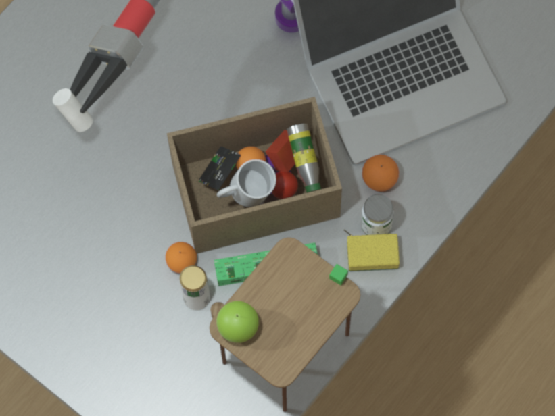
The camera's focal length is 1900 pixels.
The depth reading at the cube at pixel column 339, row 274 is 11.4 ft.
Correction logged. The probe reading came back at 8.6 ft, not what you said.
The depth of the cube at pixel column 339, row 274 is 8.6 ft.
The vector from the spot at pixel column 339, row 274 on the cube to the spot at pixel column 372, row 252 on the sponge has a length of 0.7 ft.
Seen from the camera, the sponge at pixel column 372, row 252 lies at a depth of 9.3 ft.
